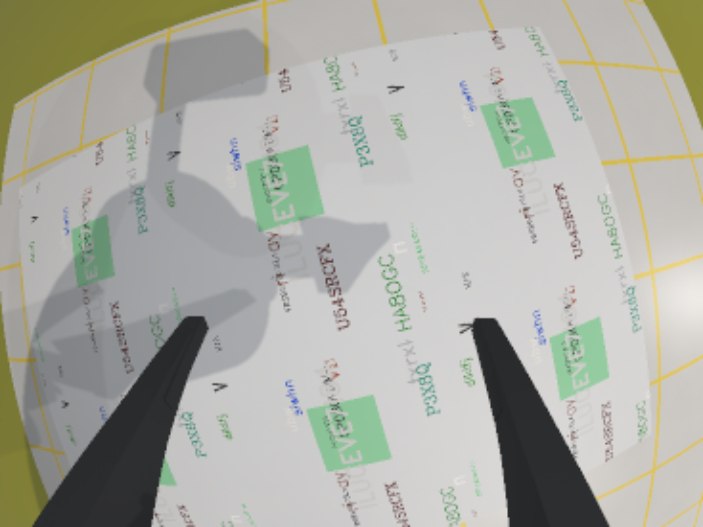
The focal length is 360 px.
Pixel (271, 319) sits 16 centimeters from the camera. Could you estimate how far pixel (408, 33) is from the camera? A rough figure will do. ~16 centimeters
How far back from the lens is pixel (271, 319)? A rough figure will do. 16 centimeters
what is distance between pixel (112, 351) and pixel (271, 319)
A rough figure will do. ~10 centimeters
